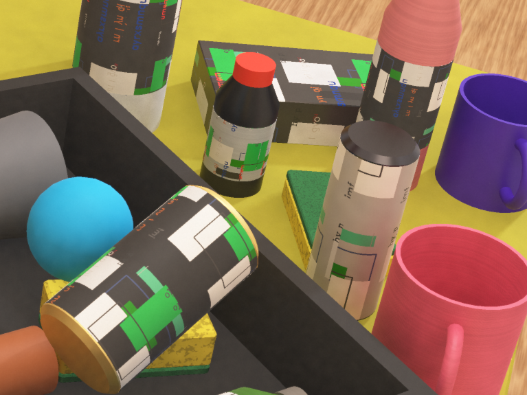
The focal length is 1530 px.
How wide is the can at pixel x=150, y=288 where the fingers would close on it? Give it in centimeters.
approximately 6.4 centimeters

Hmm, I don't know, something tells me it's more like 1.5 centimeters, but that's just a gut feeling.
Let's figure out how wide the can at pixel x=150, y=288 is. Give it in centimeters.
approximately 6.4 centimeters

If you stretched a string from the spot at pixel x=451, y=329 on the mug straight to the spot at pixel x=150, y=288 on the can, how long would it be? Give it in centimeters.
approximately 18.6 centimeters

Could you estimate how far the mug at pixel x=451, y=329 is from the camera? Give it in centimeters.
approximately 91.1 centimeters

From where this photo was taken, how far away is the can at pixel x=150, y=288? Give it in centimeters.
approximately 86.3 centimeters

